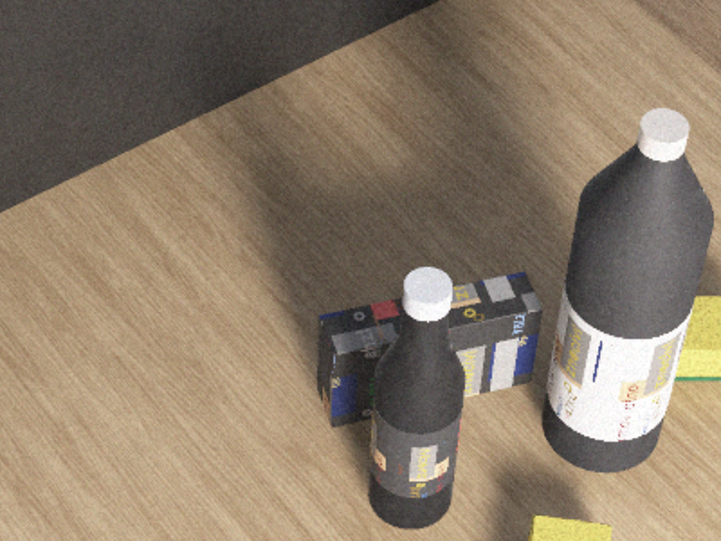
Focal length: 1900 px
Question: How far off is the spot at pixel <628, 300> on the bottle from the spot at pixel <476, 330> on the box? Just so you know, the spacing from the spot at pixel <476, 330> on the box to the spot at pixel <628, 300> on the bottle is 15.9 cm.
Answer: Straight line: 15.9 cm.

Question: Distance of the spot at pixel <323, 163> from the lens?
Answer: The camera is 156.6 cm from the spot at pixel <323, 163>.

